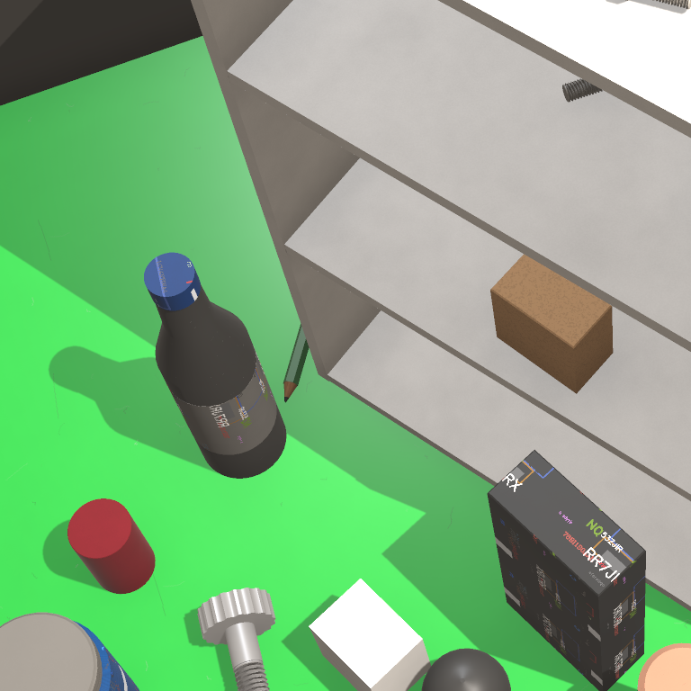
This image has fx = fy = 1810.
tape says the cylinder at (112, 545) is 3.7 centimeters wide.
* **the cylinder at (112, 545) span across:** 3.7 centimeters
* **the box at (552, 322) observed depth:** 93.1 centimeters
